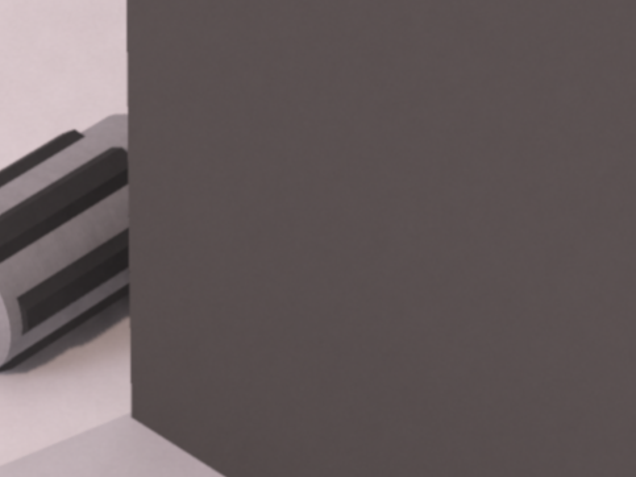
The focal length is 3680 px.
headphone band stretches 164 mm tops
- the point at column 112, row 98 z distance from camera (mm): 508
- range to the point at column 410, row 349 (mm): 403
